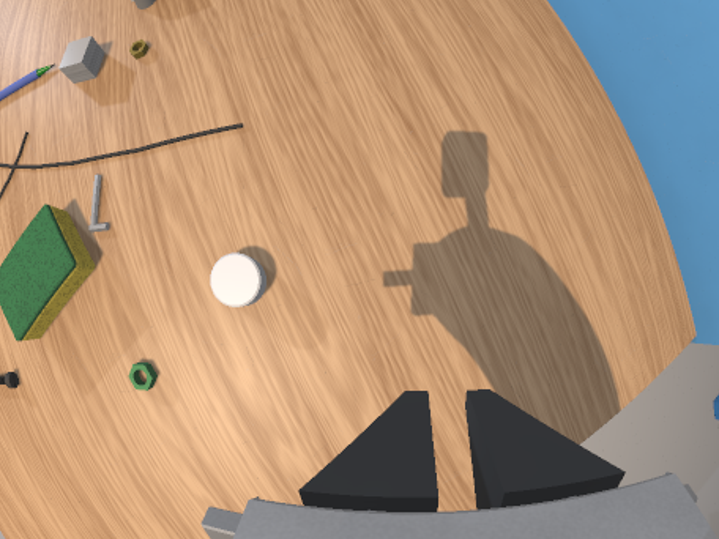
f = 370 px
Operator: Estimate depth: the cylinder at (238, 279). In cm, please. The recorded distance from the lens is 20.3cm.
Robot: 20.3 cm
